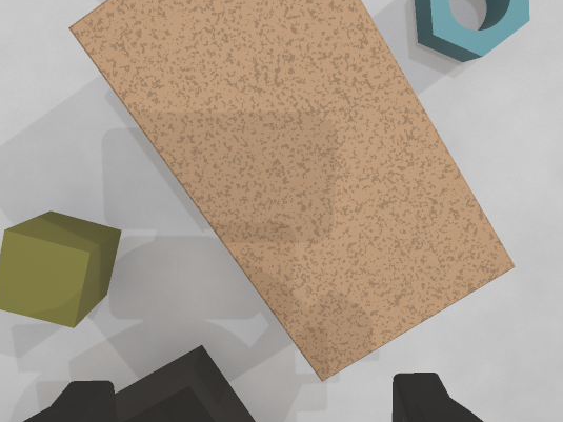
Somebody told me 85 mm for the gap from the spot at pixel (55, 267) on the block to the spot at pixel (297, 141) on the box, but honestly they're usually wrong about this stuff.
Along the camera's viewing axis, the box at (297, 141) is 141 mm out.
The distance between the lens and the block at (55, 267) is 176 mm.
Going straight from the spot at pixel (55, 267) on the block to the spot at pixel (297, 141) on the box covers 111 mm.
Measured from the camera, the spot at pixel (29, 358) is 222 mm away.
